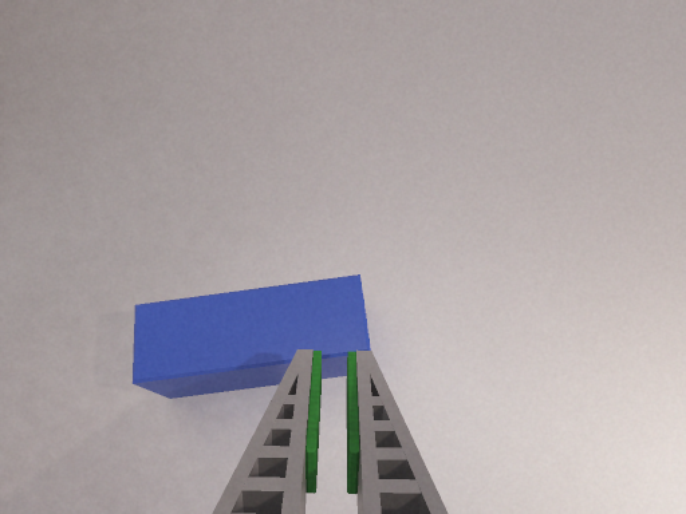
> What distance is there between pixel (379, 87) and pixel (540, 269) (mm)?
Close to 93 millimetres.
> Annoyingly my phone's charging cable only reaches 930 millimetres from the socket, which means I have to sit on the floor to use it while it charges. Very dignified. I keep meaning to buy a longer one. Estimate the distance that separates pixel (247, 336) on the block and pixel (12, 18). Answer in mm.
About 201 millimetres.
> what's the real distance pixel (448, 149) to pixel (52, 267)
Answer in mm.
~148 millimetres
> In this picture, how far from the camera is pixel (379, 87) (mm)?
It's roughly 217 millimetres from the lens.
